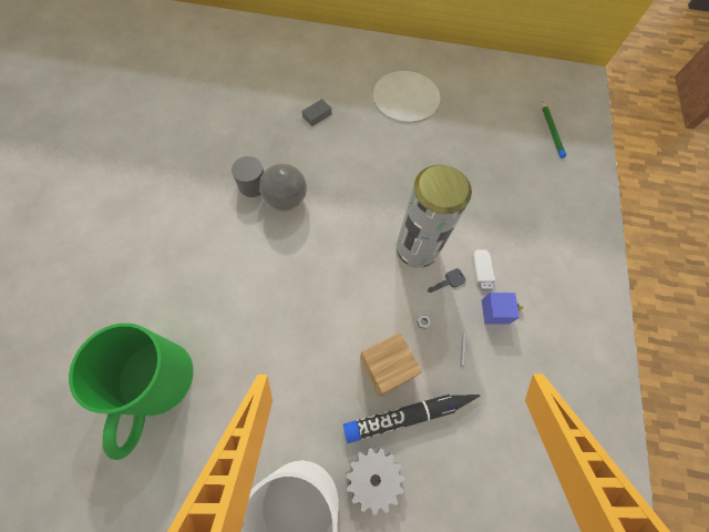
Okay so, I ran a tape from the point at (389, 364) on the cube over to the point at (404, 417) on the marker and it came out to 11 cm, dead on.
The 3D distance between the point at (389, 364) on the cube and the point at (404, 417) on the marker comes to 11 cm.
